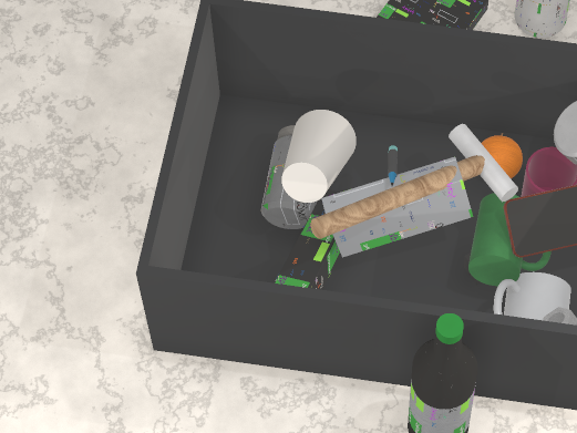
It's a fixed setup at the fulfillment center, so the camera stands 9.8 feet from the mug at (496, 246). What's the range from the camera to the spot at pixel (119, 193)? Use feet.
approximately 10.6 feet
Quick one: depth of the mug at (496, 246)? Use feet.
9.8 feet
